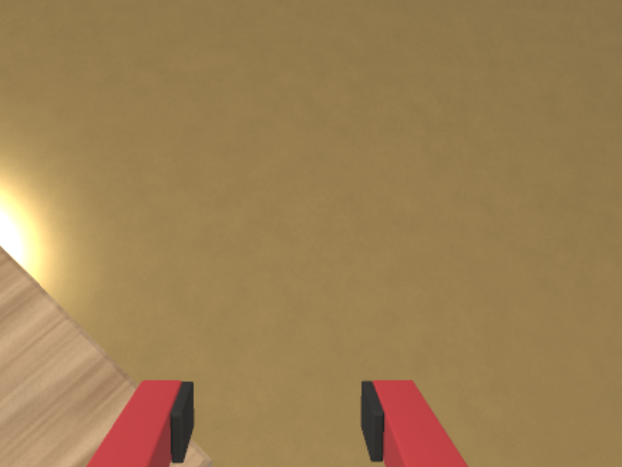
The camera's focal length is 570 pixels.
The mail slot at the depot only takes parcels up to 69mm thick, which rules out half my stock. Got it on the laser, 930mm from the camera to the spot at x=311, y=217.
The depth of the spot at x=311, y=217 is 930mm.
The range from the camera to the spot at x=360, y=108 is 1069mm.
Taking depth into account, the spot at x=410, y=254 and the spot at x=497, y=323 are 168mm apart.
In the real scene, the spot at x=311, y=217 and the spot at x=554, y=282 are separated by 410mm, point to point.
